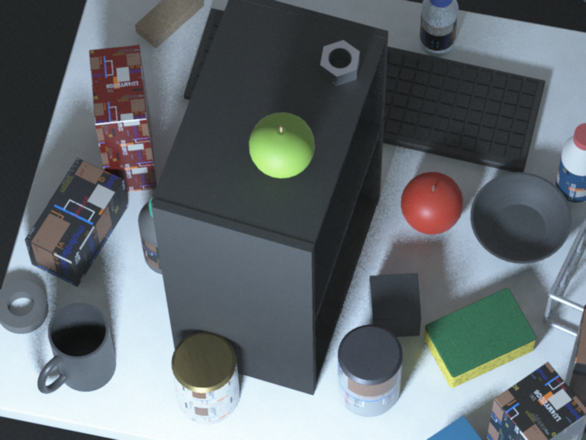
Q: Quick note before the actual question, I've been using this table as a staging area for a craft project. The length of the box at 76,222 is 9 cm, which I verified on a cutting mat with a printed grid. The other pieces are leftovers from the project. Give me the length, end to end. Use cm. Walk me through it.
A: Actual size = 9.0 cm (from the question)
There's nothing to calculate: the length is 9.0 cm.
